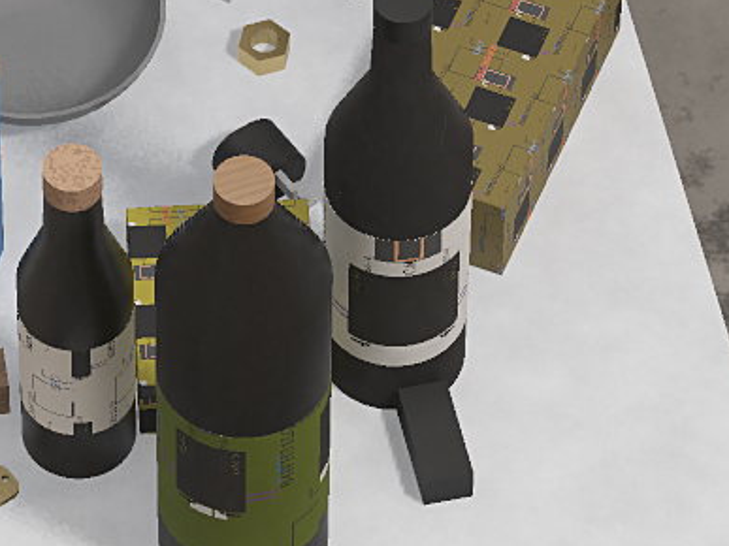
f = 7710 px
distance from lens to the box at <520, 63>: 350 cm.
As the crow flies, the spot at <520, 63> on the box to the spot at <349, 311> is 17 cm.
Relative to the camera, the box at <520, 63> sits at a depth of 350 cm.
